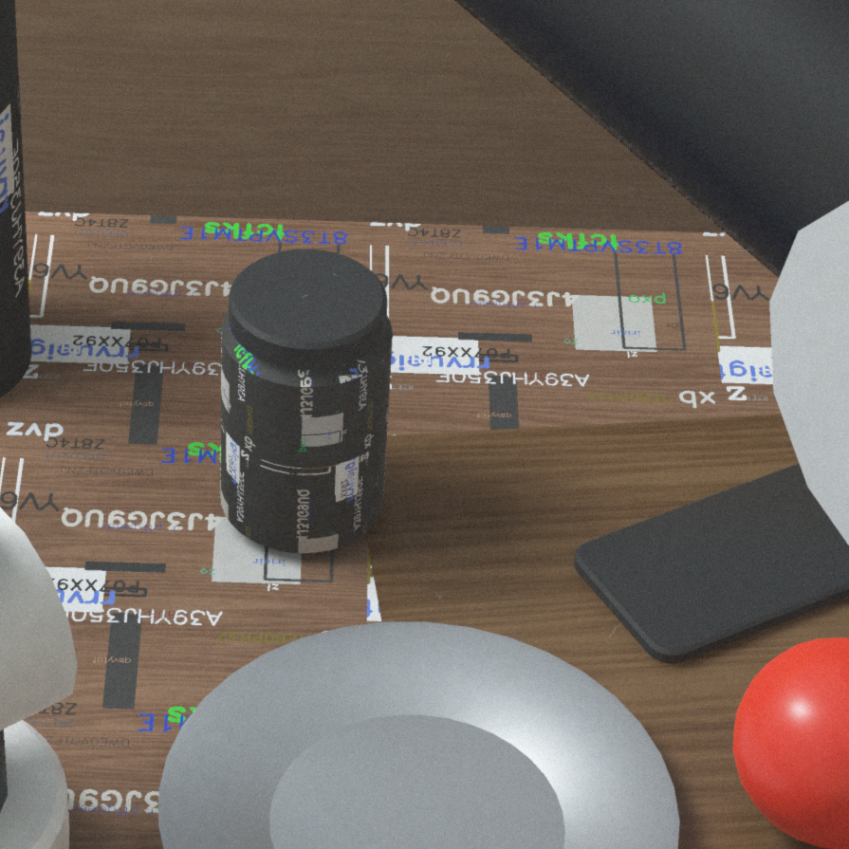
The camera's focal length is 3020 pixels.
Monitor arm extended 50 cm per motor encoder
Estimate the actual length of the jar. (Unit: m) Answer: 0.13 m
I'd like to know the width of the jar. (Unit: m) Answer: 0.07 m
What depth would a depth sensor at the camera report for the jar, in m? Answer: 1.26 m
